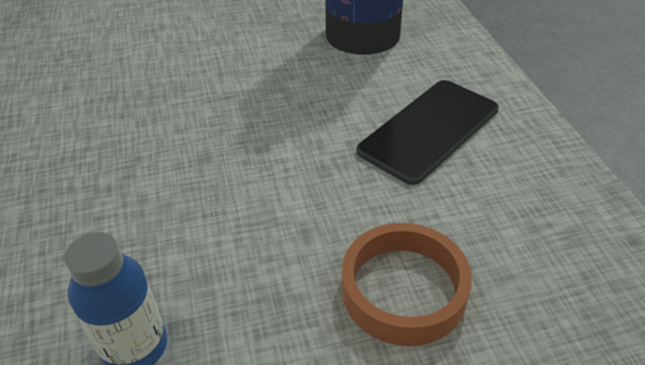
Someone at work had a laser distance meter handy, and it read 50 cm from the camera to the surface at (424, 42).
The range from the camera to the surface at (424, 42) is 50 cm.
